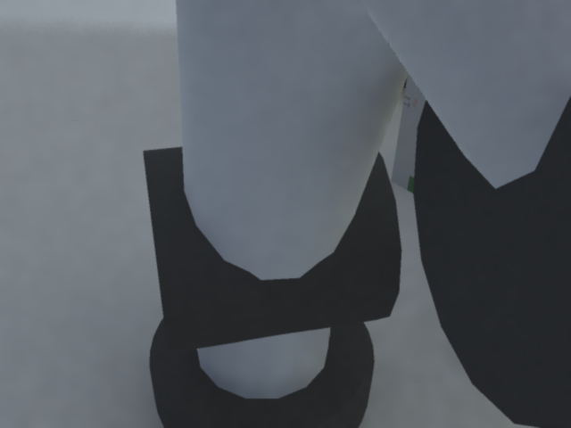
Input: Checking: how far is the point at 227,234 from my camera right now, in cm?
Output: ~25.3 centimeters.
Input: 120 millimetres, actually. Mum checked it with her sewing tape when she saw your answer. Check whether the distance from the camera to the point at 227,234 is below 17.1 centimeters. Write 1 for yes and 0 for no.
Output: 1
